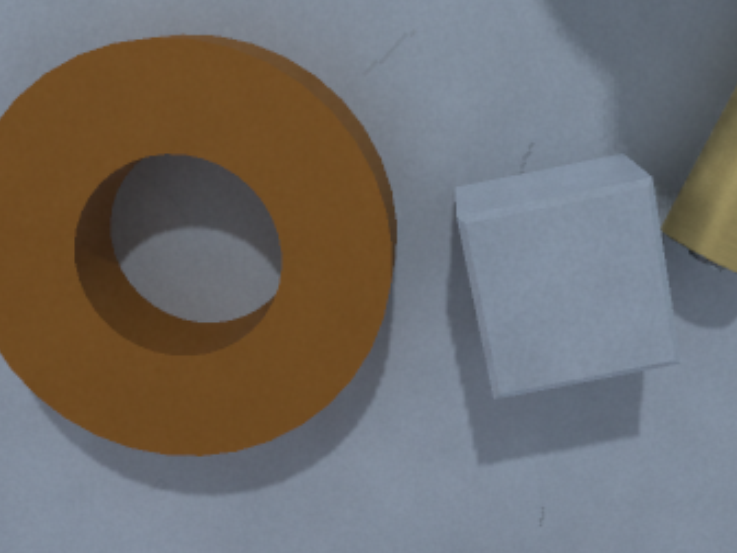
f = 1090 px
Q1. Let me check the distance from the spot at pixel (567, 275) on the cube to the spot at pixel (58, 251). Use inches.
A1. ~3.1 inches

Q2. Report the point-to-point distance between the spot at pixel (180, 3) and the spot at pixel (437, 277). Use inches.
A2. Around 2.4 inches, point to point.

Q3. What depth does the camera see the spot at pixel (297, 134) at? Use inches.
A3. Maybe 6.5 inches.

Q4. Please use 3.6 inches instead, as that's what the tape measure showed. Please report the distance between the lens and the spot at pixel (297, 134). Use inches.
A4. The stated value is 3.6 inches.

